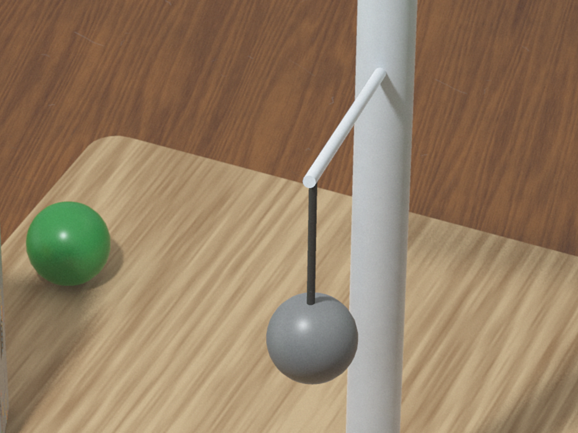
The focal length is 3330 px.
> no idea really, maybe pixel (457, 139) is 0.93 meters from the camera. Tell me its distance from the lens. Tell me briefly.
1.88 meters or so.
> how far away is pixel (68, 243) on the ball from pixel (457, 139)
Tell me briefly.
Close to 0.26 meters.
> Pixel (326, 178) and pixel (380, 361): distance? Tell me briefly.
It's about 0.34 meters.
